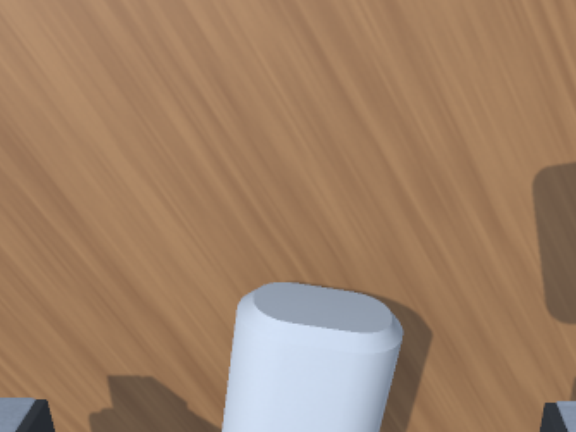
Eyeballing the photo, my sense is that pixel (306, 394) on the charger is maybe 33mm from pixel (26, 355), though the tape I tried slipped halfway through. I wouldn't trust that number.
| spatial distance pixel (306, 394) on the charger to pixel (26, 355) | 64mm |
